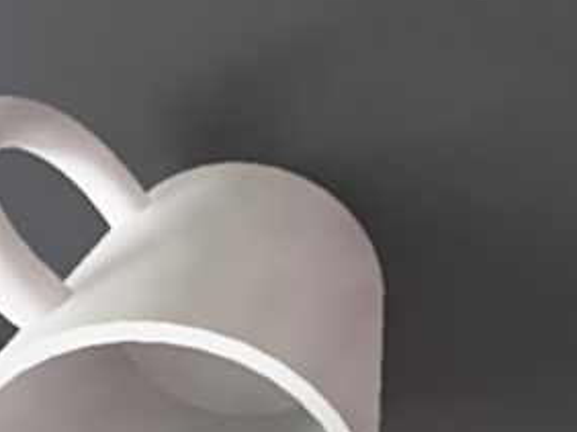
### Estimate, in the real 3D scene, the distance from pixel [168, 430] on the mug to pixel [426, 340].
The distance is about 69 millimeters.

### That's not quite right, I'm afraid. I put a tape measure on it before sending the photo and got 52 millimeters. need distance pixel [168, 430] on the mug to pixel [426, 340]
No need to estimate: it's 52 millimeters.

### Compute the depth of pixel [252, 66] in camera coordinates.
The camera is 152 millimeters from pixel [252, 66].

